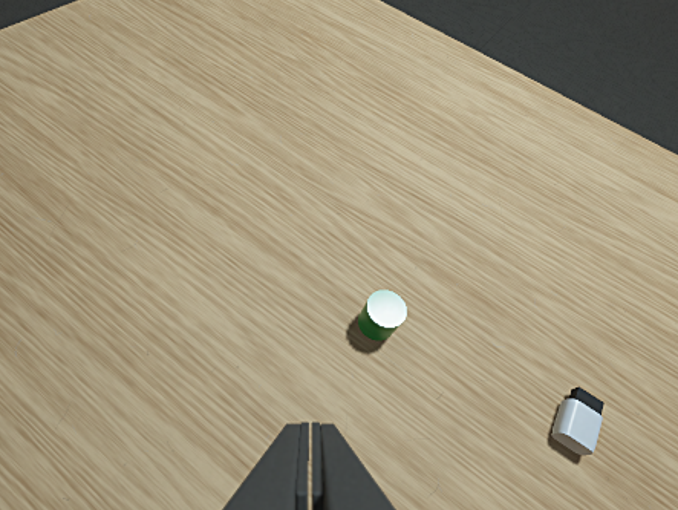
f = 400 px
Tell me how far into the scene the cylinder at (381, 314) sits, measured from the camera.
roughly 29.3 centimeters
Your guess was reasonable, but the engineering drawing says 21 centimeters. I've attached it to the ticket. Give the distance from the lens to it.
21 centimeters
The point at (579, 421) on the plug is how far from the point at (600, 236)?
roughly 15.2 centimeters
